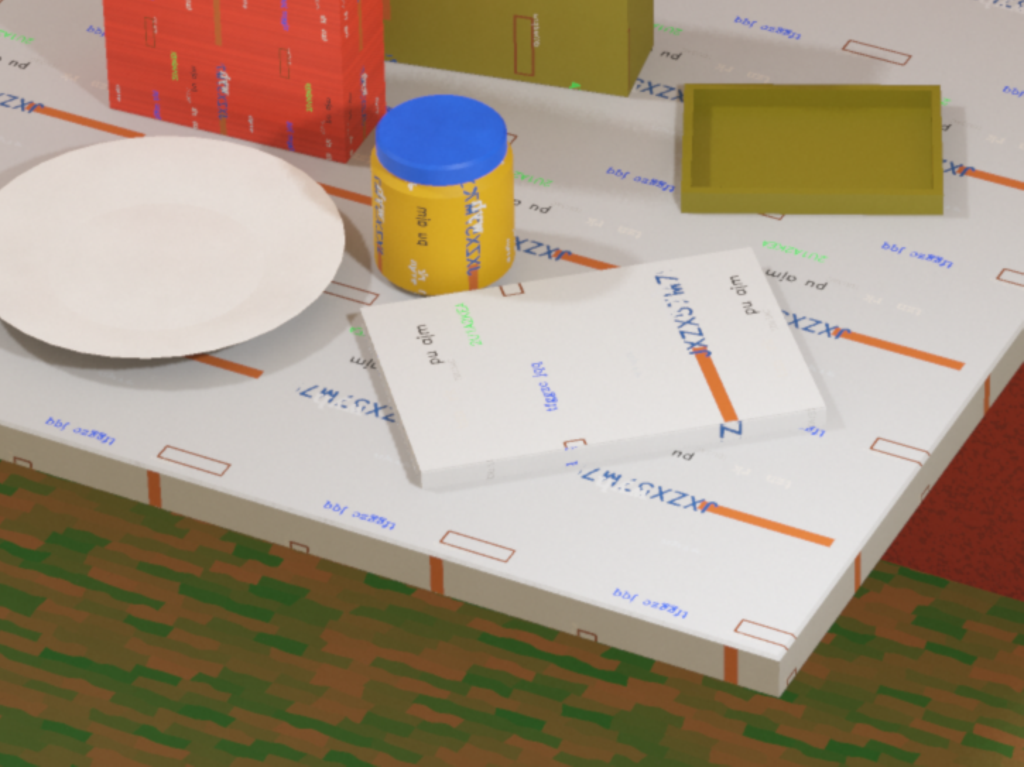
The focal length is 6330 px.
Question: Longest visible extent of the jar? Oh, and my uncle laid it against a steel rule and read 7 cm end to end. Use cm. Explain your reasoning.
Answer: True size ≈ 7.0 cm (as stated)
Answer: 7.0 cm
